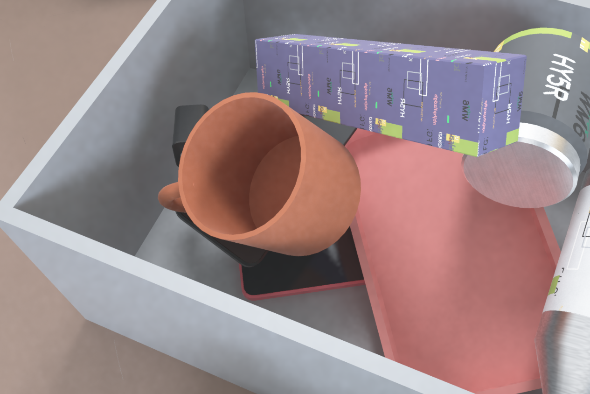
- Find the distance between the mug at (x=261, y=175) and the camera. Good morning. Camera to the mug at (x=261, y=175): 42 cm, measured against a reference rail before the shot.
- 42 cm.
